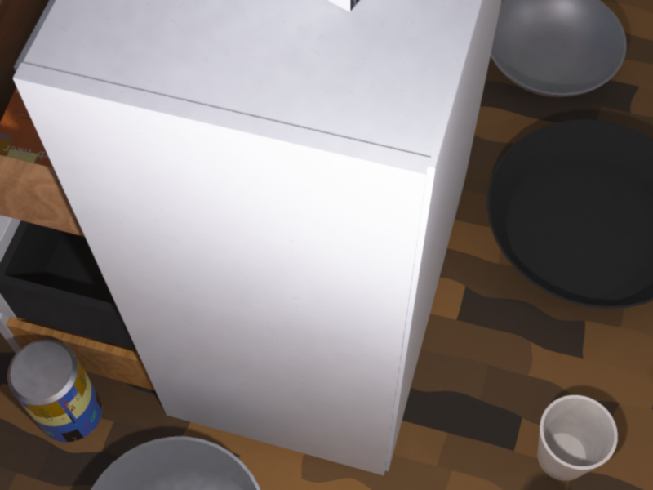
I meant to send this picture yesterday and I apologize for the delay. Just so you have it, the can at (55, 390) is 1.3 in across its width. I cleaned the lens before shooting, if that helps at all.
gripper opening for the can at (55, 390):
1.3 in.
